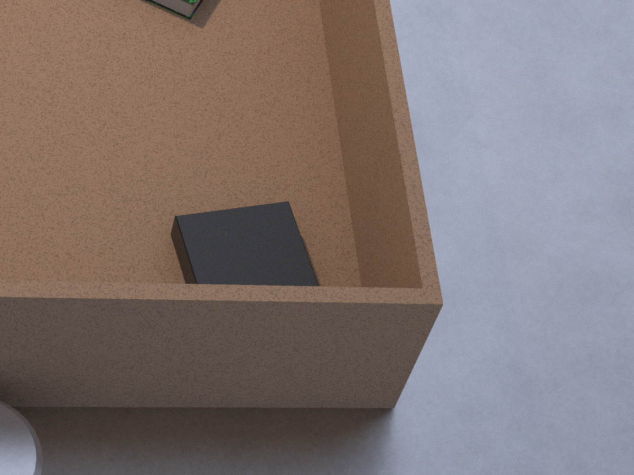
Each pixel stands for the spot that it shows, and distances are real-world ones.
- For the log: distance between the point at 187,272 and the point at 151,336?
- Approximately 116 mm
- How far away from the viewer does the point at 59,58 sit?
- Approximately 1255 mm
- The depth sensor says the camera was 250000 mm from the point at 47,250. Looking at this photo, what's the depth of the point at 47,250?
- It looks closer to 1163 mm, so I'd double-check that 250000 mm.
